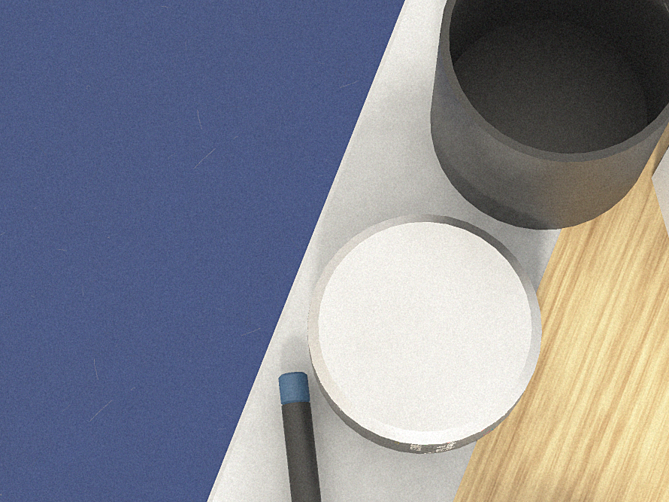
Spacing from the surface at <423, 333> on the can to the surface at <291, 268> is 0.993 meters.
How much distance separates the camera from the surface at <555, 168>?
0.65 meters

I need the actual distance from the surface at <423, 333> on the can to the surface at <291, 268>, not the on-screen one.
0.993 meters

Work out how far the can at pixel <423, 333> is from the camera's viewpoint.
0.689 meters

